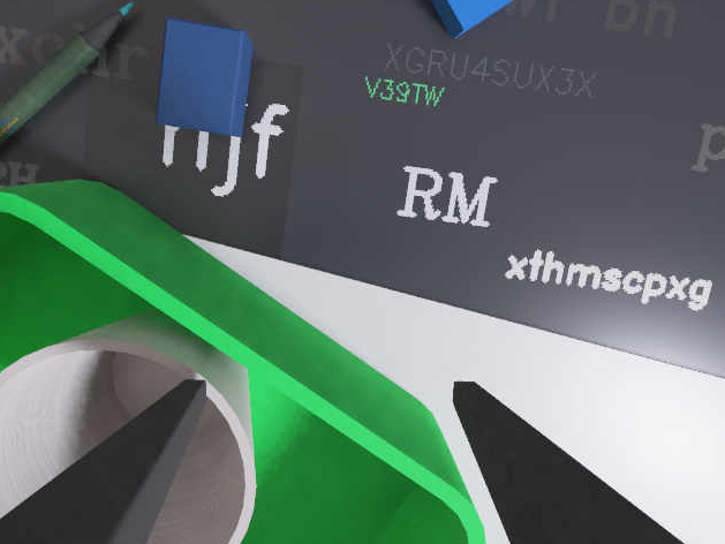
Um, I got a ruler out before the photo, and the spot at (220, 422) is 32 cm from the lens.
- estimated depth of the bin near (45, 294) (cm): 31
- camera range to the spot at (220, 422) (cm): 32
